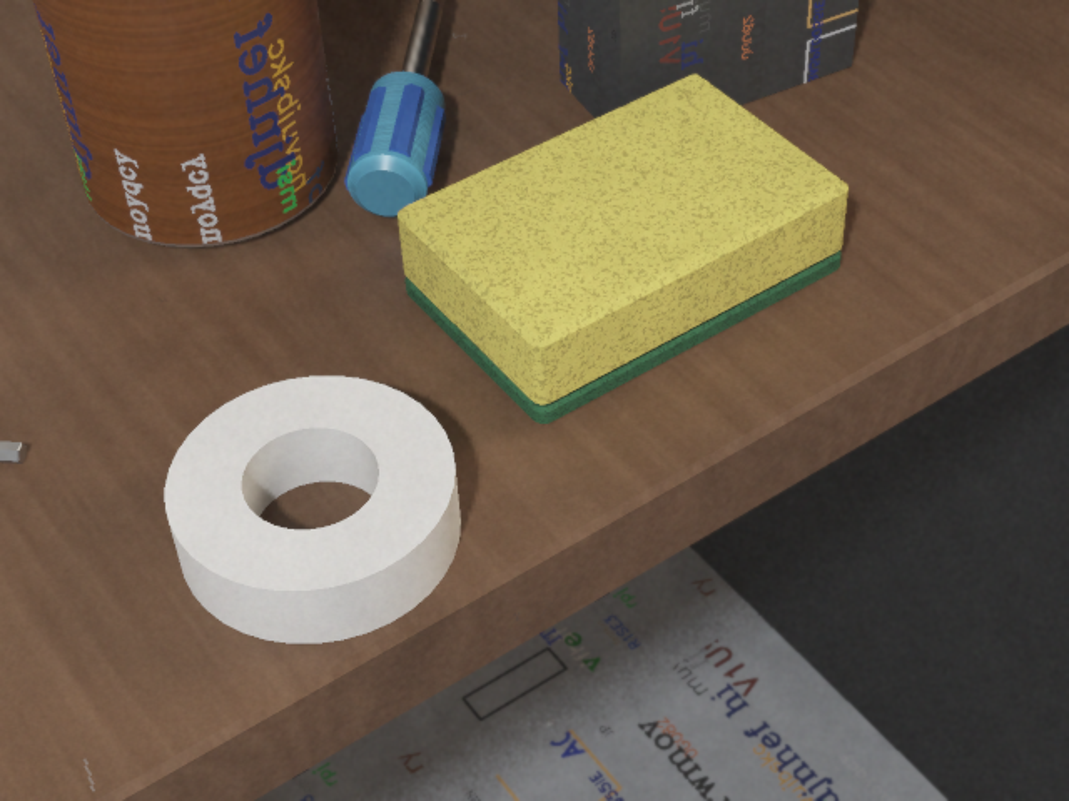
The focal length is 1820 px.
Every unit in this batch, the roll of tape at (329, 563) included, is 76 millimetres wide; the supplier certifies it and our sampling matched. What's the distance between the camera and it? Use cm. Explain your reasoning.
Actual size ~ 7.6 cm (as stated)
Edge pixels: (176, 544), (455, 474)
Apparent size = sqrt((455 - 176)**2 + (544 - 474)**2) = 288 px
Depth = focal length * actual size / apparent size = 1820 * 7.6 / 288 = 48.0 cm
